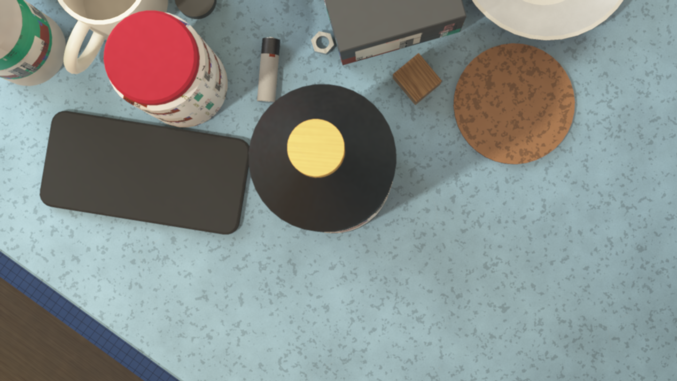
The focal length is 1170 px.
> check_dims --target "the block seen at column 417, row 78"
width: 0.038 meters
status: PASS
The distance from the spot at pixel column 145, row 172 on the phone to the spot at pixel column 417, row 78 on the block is 0.304 meters.
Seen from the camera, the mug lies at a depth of 1.151 meters.
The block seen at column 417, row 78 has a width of 0.038 meters.
